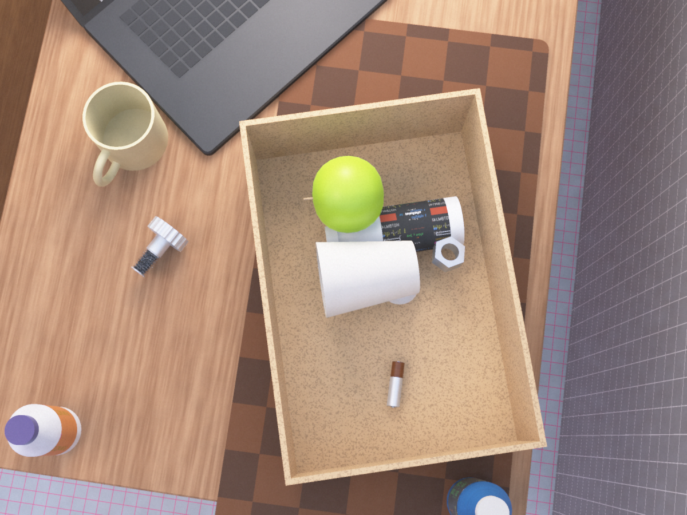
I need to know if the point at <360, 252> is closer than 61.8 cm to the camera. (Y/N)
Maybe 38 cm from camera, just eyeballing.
N.
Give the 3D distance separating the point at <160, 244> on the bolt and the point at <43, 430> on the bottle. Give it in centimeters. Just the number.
23.9
